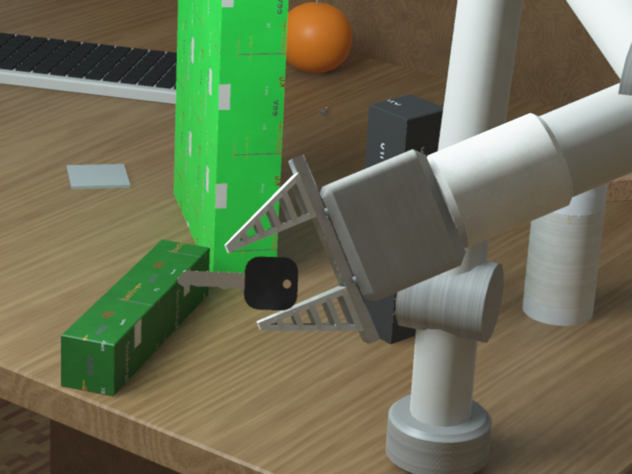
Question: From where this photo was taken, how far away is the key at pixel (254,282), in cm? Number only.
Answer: 91.2

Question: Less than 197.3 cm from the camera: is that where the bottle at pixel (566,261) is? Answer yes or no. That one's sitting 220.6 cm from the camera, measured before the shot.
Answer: no

